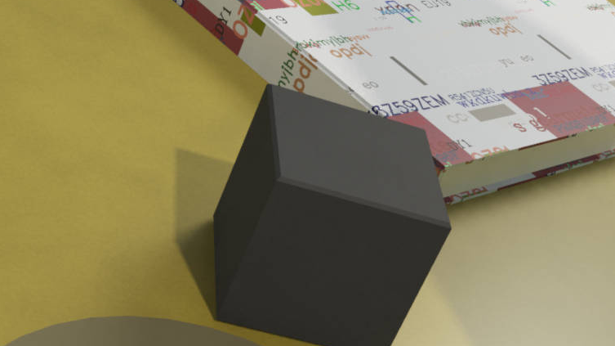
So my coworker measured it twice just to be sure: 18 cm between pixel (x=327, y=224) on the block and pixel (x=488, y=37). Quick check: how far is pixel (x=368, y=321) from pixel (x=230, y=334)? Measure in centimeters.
~3.2 cm

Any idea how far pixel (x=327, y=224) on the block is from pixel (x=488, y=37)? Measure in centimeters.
18 cm

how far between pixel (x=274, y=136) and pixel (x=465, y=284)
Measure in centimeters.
~8.2 cm

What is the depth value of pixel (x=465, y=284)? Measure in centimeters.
~35.7 cm

